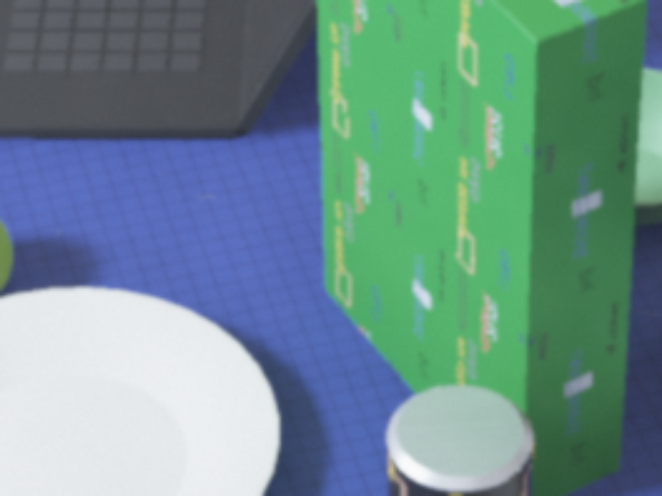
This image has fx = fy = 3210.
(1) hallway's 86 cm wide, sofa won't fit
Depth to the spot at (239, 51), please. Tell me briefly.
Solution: 184 cm, roughly.
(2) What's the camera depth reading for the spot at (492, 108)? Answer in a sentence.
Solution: It's roughly 145 cm from the lens.
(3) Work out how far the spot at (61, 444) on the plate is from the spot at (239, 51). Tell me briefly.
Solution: Somewhere around 31 cm.
